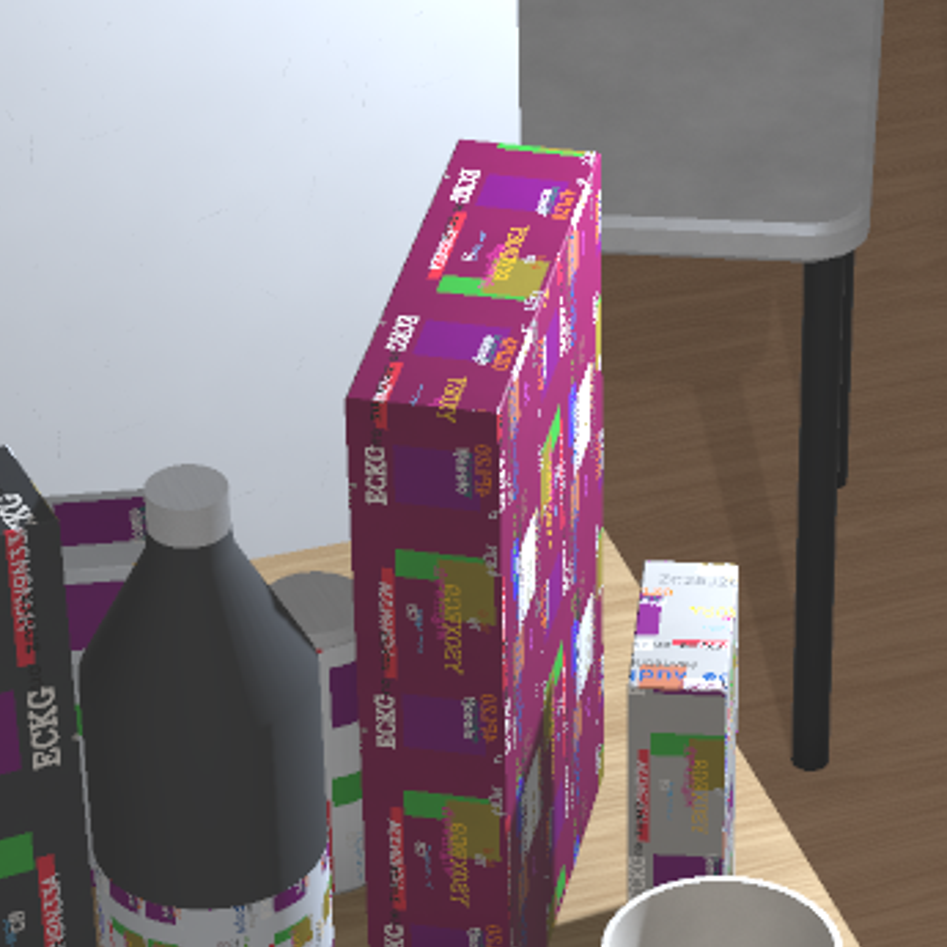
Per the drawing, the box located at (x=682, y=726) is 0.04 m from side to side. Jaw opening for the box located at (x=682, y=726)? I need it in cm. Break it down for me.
Physical size = 4.0 cm, as given
Answer: 4.0 cm
